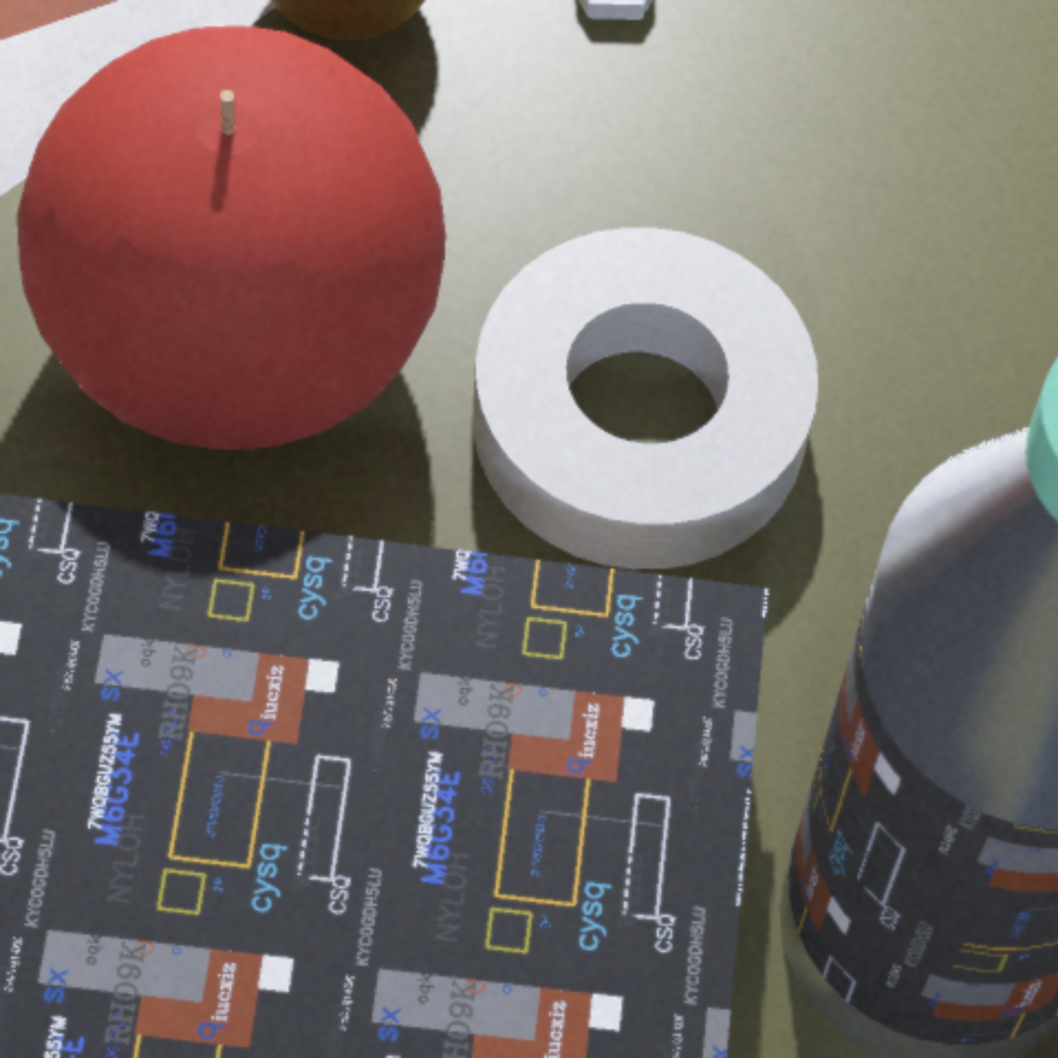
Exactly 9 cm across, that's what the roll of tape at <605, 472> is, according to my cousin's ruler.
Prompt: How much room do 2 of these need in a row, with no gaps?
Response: That comes to 18 cm.

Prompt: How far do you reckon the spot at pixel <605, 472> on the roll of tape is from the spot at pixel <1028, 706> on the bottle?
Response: 23.5 cm

